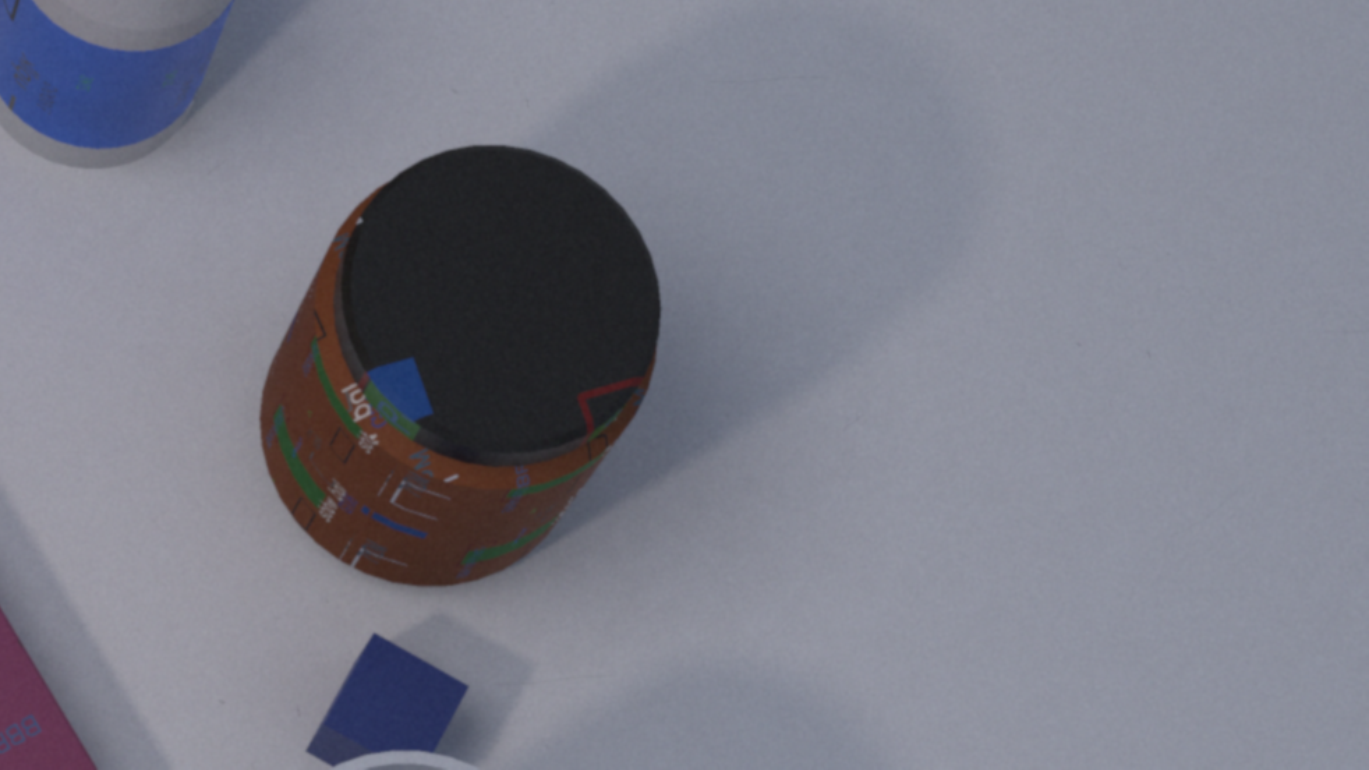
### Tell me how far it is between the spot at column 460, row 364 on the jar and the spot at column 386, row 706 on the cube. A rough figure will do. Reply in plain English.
Roughly 10cm.

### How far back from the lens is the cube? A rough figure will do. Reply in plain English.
125cm, roughly.

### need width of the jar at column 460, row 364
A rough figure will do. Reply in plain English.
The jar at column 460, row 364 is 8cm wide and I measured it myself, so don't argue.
That's given as 8cm.

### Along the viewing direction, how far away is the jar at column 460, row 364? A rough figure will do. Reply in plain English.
It's 116cm away.

